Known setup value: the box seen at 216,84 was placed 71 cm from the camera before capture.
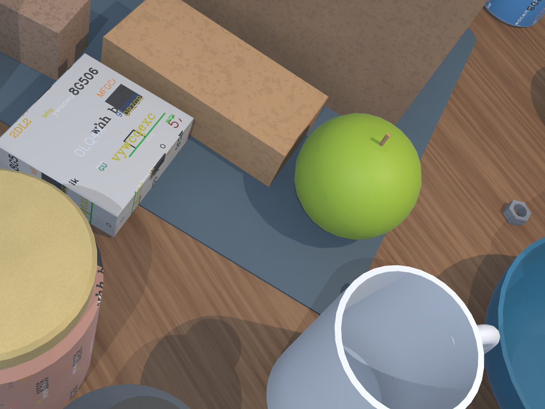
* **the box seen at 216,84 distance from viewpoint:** 71 cm
